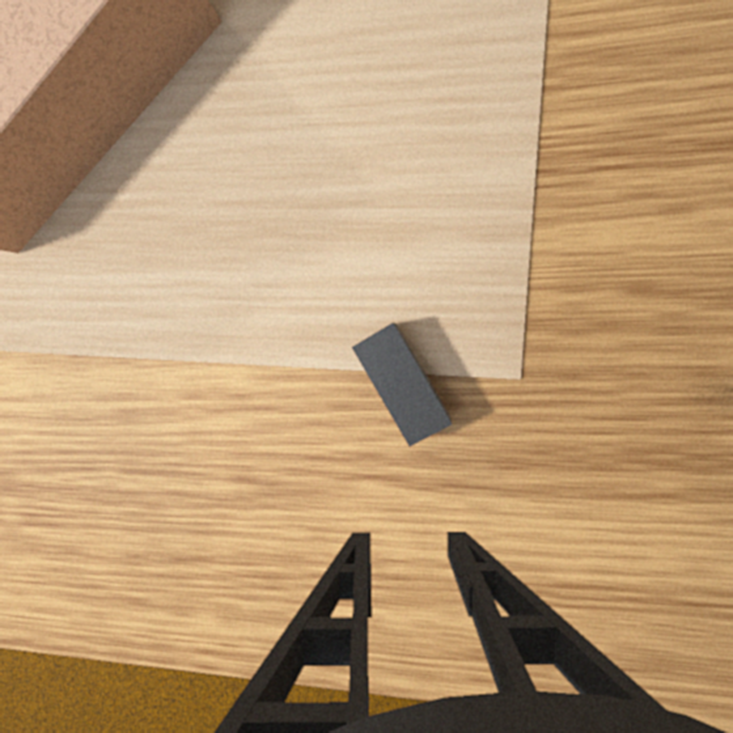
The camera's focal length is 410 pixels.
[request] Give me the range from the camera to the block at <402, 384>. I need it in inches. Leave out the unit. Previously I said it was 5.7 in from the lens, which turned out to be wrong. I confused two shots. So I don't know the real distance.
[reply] 8
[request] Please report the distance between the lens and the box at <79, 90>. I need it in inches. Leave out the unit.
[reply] 7.9
